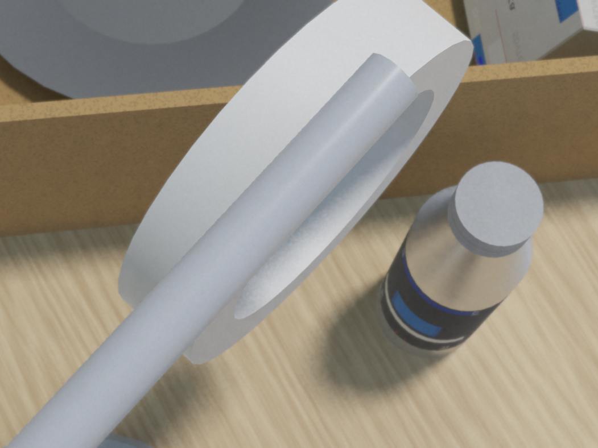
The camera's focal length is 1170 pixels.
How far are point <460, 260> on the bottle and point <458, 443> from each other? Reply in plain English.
~0.125 metres
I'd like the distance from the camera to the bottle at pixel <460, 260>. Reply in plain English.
It's 0.404 metres away.
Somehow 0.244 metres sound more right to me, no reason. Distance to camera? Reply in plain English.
It's 0.404 metres away.
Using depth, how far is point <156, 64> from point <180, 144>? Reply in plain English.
Estimated: 0.101 metres.
